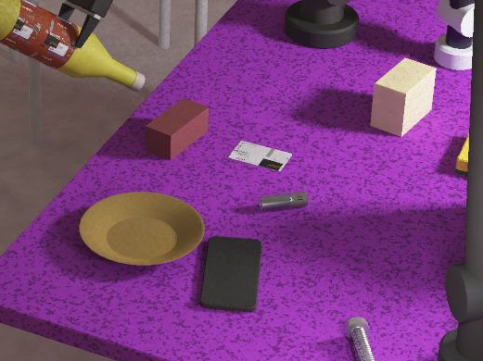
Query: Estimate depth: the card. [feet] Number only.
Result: 8.4
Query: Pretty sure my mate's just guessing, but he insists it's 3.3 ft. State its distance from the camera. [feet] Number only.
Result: 8.4
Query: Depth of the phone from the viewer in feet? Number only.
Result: 7.5
